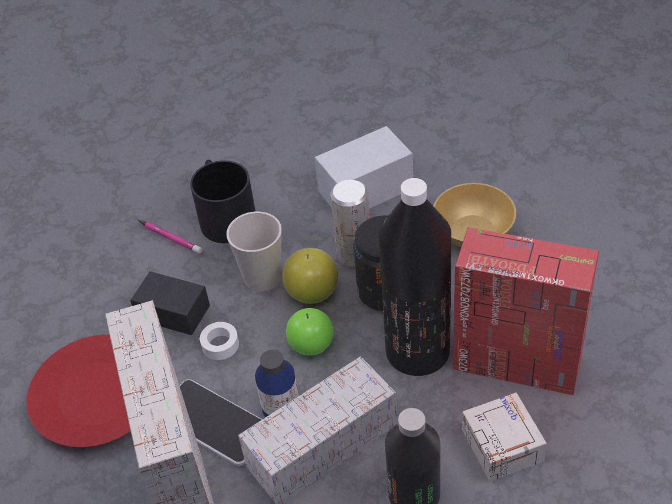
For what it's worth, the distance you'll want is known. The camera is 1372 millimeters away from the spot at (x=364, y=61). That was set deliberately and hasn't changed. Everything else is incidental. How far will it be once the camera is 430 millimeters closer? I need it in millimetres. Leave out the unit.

942

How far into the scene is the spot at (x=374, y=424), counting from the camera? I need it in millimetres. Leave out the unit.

964

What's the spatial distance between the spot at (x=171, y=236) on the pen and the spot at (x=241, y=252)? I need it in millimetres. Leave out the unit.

139

